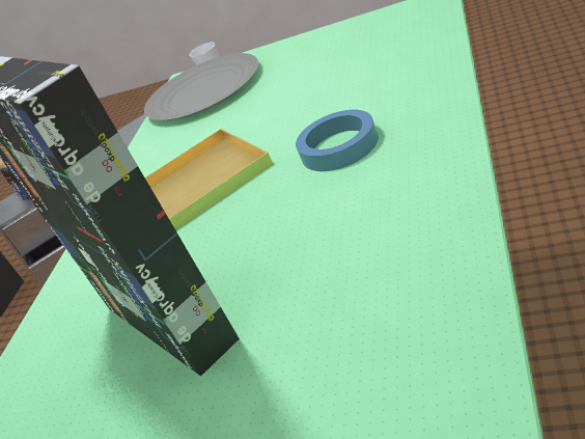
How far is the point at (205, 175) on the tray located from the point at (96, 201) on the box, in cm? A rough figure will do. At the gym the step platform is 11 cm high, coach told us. ~42 cm
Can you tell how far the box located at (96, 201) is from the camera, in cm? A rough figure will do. ~51 cm
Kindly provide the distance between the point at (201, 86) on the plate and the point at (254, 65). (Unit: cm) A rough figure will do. ~11 cm
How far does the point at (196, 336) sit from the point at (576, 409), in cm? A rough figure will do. ~109 cm
